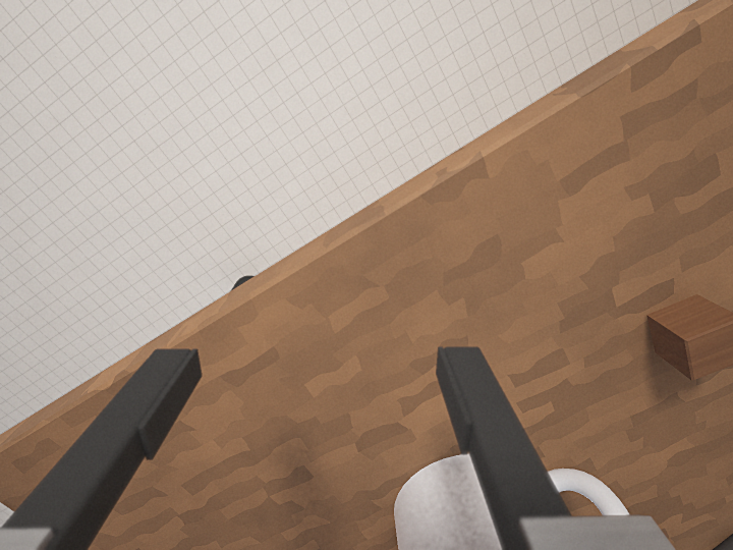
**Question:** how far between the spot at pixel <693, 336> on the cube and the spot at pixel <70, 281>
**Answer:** Just about 126.3 centimeters.

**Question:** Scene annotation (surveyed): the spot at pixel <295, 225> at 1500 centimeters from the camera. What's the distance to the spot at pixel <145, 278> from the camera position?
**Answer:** That's 103.9 centimeters.

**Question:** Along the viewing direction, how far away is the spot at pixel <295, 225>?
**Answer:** 1500 centimeters can't be right. It looks like about 100.6 centimeters.

